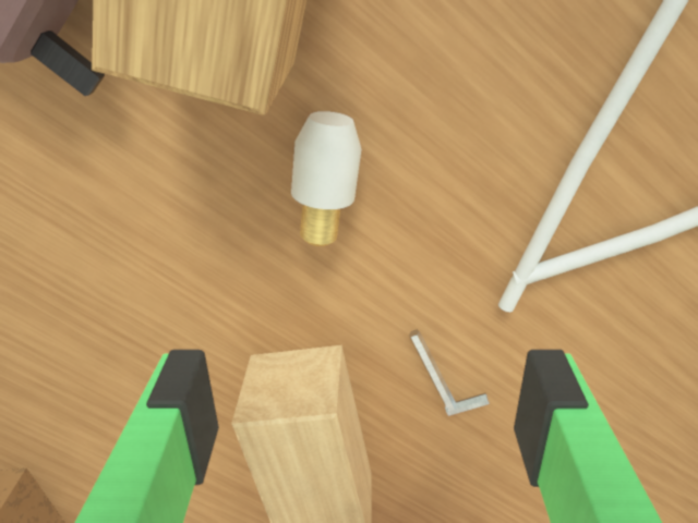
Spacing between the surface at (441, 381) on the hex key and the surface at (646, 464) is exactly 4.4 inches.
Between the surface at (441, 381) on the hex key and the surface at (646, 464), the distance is 4.4 inches.
